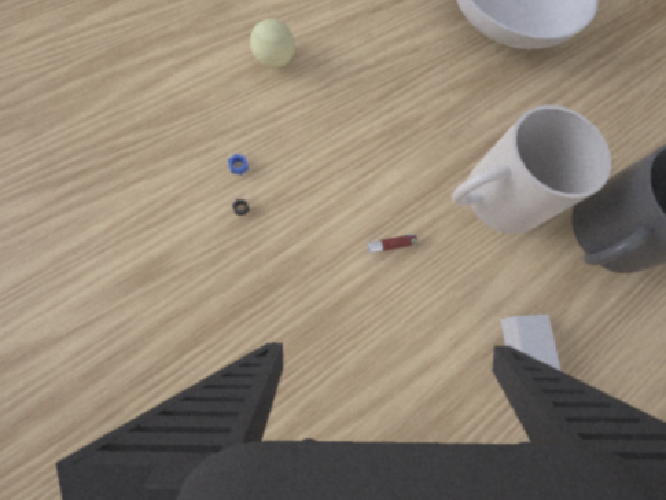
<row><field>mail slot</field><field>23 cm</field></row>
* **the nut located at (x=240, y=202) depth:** 34.9 cm.
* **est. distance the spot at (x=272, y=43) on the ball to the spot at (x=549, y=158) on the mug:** 27.9 cm.
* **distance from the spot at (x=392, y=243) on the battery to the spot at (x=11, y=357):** 30 cm.
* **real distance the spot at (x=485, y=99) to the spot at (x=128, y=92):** 35.7 cm.
